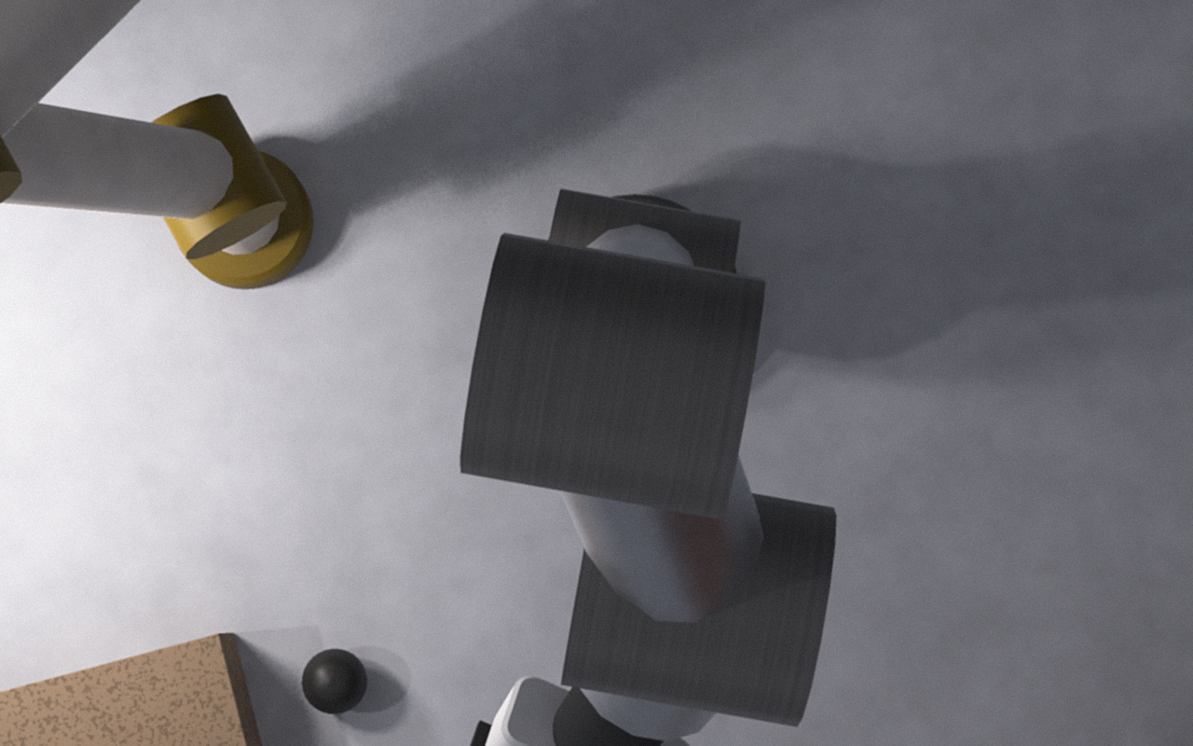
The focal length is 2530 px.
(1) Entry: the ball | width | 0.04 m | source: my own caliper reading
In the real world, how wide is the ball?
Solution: 0.04 m
